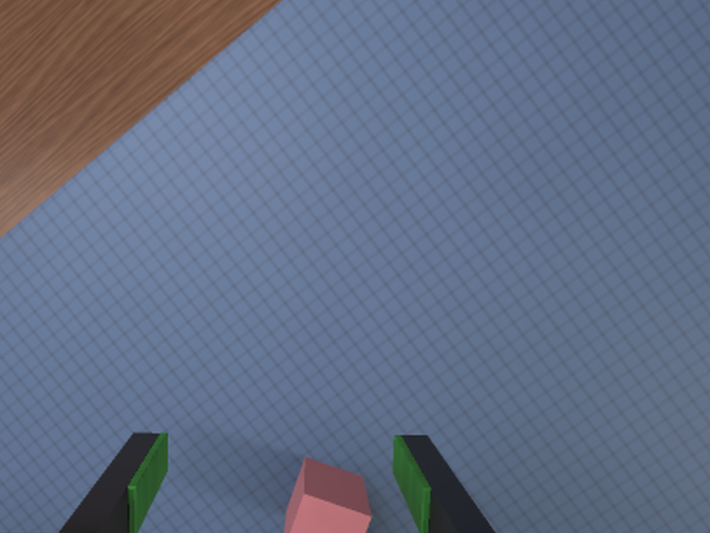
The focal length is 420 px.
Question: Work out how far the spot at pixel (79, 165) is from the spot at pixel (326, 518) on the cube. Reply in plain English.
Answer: 1.163 m or so.

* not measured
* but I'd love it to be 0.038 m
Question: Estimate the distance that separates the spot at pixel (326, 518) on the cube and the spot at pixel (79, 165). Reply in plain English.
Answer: Just about 1.163 m.

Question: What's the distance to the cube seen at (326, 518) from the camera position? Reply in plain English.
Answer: Roughly 0.203 m.

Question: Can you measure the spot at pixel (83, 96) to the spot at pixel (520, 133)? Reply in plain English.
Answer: About 1.181 m, straight-line.

